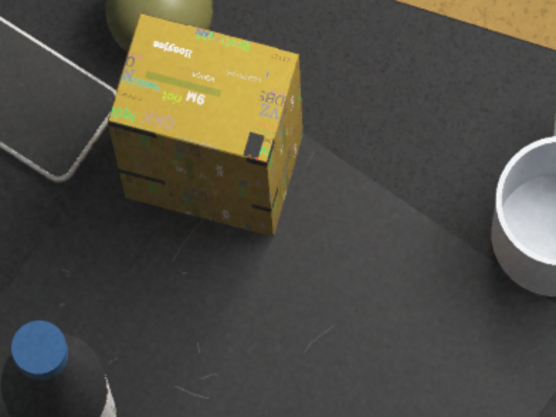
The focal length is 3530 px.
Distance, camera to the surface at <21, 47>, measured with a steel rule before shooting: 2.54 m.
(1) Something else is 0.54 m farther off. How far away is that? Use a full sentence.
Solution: That would be 3.08 m.
